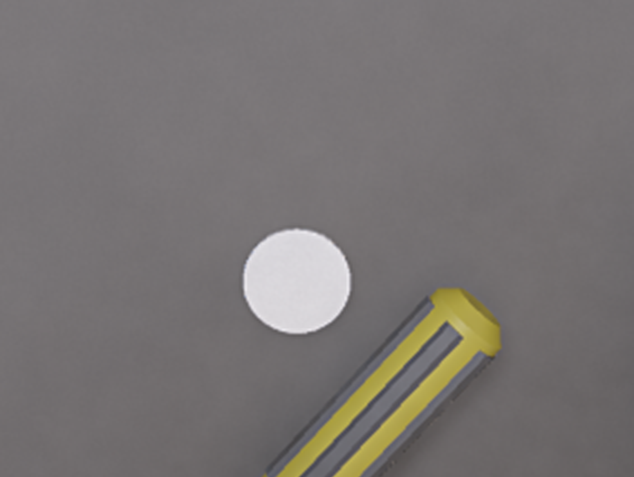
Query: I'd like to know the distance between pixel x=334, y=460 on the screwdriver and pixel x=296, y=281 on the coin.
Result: about 4 cm
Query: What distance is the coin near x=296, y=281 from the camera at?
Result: about 21 cm
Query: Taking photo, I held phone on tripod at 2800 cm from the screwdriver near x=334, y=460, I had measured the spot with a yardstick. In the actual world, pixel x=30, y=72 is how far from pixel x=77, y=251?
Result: about 4 cm
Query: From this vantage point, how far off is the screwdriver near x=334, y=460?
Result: About 20 cm, going by the photo. Is 2800 cm a typo?
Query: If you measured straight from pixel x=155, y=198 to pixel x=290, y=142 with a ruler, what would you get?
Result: about 3 cm
